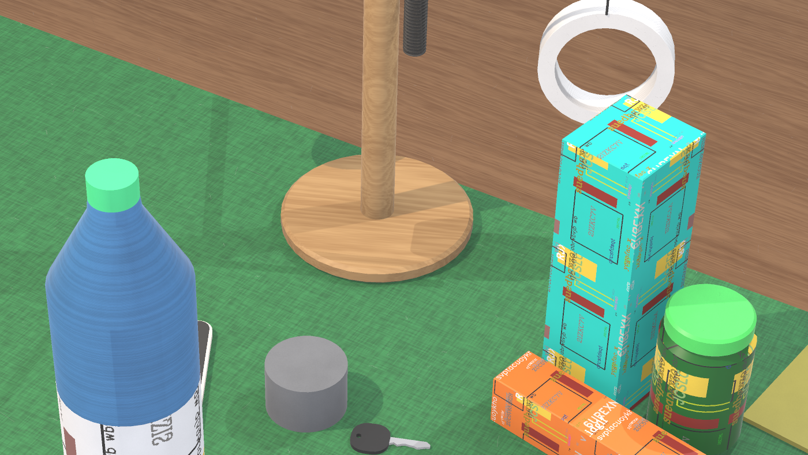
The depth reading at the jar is 1361 mm.
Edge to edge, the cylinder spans 57 mm.
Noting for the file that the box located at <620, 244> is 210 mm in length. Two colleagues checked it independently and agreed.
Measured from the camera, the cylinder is 1401 mm away.
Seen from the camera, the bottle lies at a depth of 1153 mm.
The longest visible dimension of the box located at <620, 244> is 210 mm.
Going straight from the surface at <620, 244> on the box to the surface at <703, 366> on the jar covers 101 mm.
